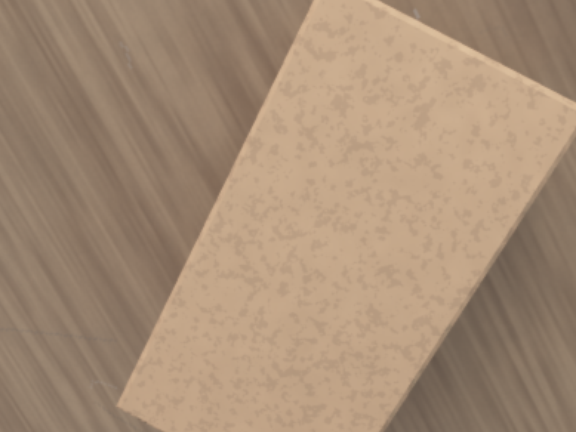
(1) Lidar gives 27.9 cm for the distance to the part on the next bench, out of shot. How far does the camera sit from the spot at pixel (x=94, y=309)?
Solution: 15.7 cm
